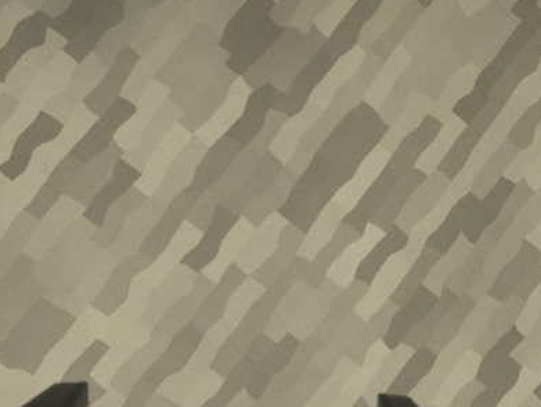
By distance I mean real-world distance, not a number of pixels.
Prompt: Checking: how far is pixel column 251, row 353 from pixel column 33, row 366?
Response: ~8.3 centimeters

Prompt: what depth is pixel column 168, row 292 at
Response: 24.9 centimeters, roughly.

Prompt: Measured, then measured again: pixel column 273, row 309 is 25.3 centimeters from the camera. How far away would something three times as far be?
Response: That comes to 75.9 centimeters.

